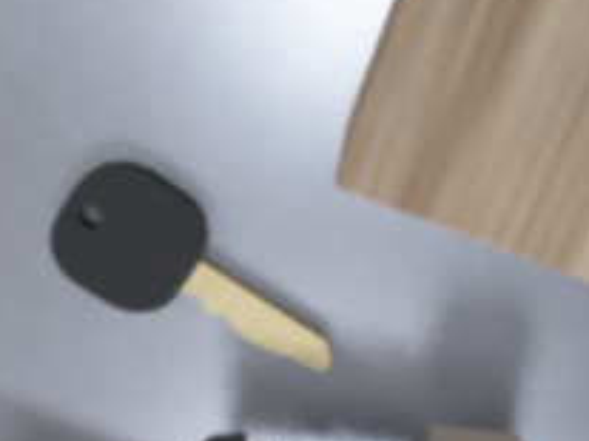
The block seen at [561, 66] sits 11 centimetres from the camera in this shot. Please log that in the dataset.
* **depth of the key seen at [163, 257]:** 16 centimetres
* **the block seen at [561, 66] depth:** 11 centimetres
